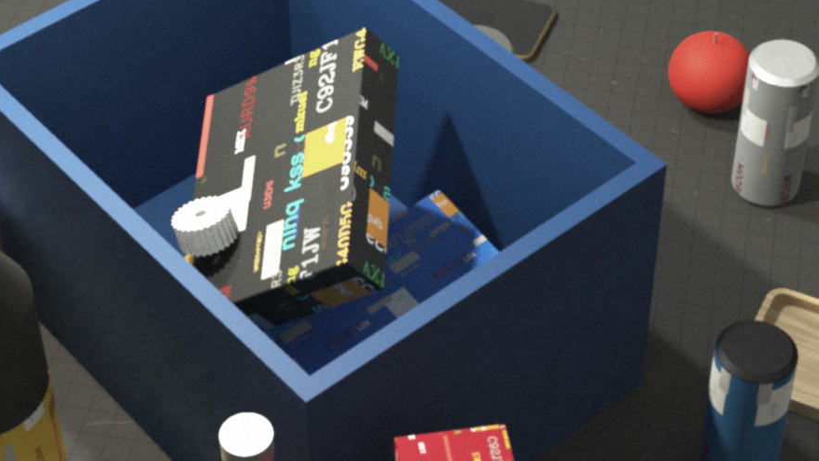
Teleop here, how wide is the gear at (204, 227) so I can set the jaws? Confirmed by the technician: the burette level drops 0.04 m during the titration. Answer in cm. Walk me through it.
Depth ≈ 129.9 cm
Opposite edges: (177, 236), (233, 217)
Span in the image = sqrt((233 - 177)^2 + (236 - 217)^2) = 59 px
Focal length ≈ 1940 px
True span = depth * span in the image / focal length = 129.9 * 59 / 1940 = 4.0 cm
